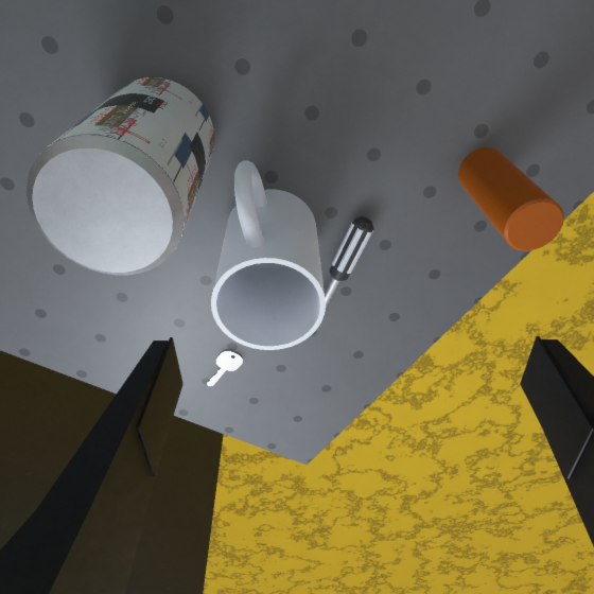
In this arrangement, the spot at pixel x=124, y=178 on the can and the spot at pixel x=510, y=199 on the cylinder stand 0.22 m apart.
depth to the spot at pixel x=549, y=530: 2.043 m
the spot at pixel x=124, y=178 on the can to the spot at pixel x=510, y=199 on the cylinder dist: 0.22 m
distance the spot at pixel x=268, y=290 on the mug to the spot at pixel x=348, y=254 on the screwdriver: 0.07 m
